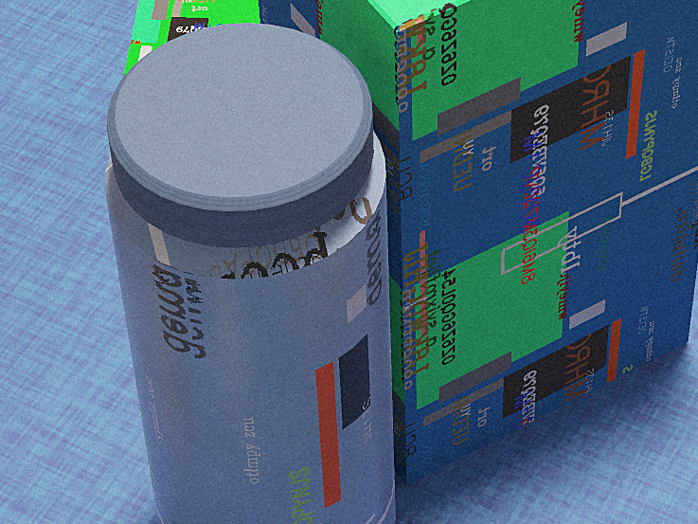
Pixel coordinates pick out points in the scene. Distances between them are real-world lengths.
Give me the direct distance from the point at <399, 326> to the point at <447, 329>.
1.5 centimetres.
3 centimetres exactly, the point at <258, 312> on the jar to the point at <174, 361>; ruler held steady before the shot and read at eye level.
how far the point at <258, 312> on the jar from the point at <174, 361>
3 centimetres.
